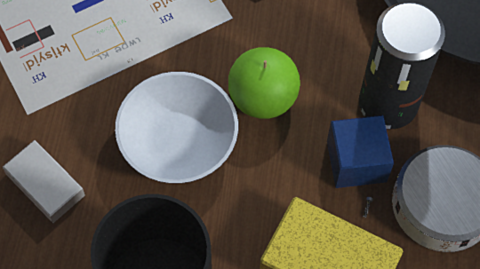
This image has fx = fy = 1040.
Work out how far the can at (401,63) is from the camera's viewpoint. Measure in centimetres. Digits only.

80.9

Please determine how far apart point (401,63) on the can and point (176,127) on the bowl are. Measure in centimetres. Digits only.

21.6

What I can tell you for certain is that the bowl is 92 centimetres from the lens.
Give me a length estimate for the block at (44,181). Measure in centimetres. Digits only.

6.6

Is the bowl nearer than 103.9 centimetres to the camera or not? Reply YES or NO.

YES

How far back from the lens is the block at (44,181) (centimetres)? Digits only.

88.4

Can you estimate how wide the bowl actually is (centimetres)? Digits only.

10.4

